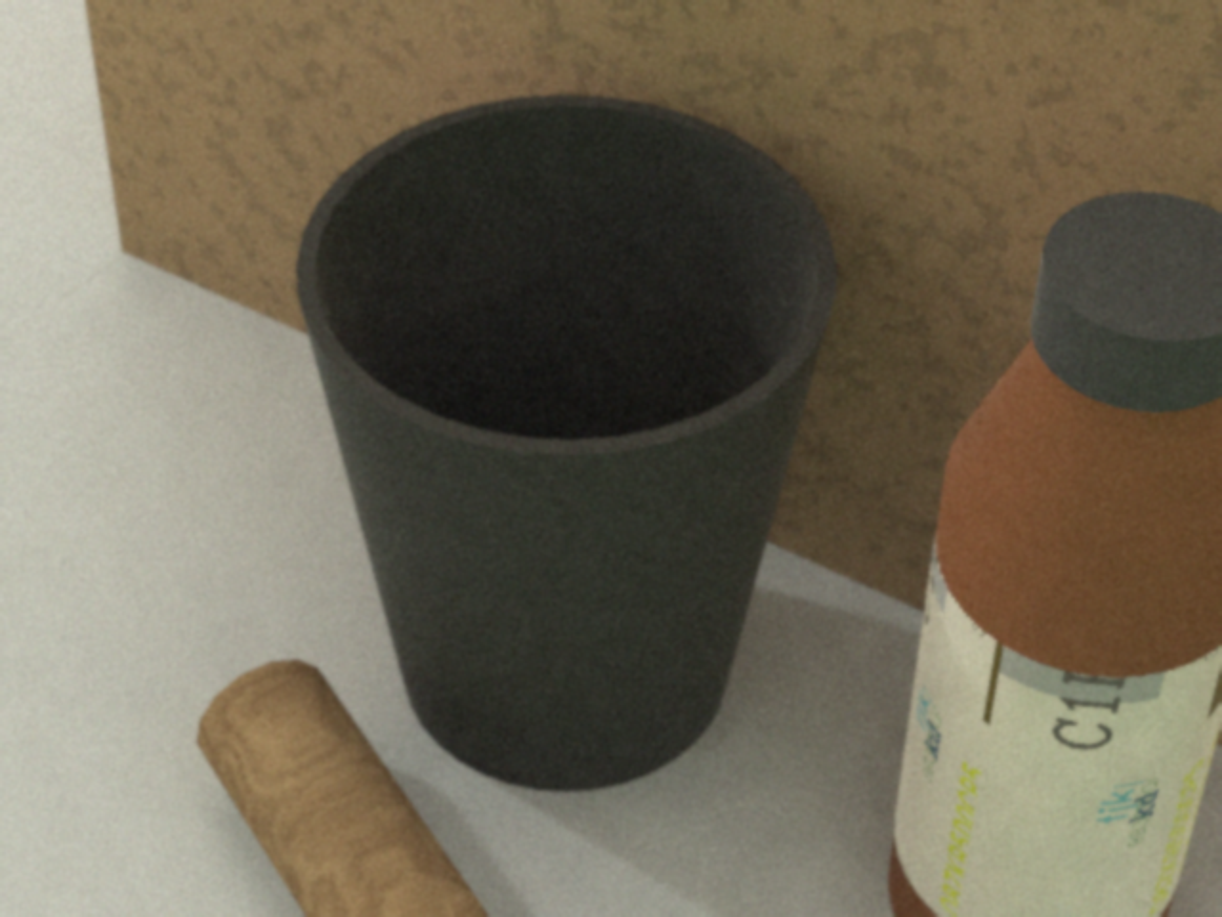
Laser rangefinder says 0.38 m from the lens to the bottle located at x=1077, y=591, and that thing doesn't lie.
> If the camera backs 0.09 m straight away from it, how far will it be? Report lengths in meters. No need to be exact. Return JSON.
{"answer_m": 0.47}
